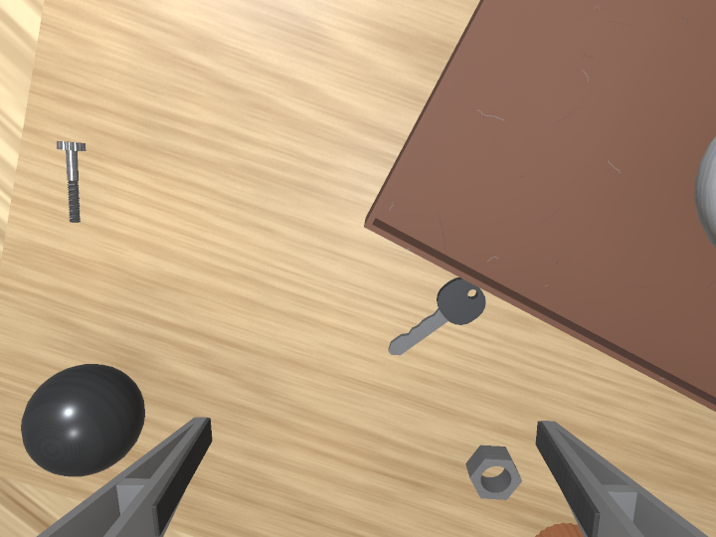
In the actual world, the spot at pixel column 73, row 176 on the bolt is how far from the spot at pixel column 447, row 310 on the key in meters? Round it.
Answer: 0.16
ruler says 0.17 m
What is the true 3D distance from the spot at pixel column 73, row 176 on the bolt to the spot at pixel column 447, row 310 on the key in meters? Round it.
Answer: 0.17
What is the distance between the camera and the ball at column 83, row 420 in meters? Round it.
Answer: 0.19
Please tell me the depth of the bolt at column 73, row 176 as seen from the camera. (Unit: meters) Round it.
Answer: 0.2
